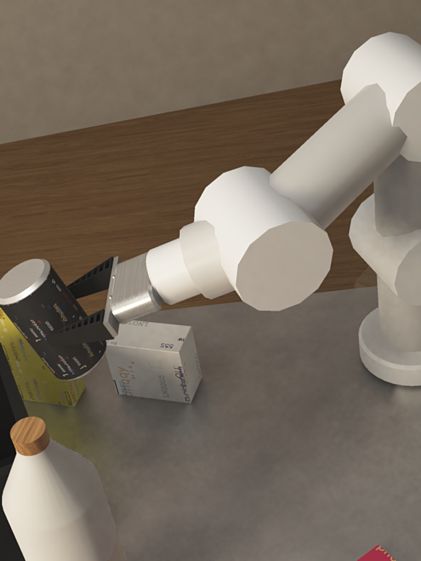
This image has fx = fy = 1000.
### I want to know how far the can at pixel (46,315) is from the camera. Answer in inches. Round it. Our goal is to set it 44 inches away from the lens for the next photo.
39 inches.

